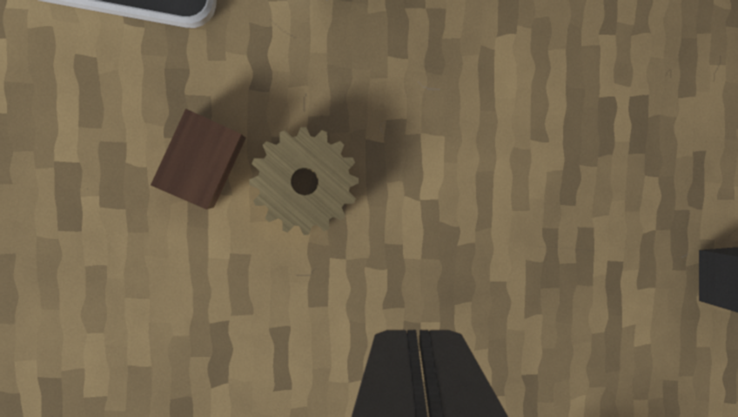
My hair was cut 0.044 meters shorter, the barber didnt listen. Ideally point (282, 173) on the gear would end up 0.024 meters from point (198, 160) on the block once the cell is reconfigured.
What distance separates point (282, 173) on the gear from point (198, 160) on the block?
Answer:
Looks like 0.032 meters.
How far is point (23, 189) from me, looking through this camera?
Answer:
I'd estimate 0.177 meters.
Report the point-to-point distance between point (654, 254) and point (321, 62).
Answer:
Just about 0.182 meters.
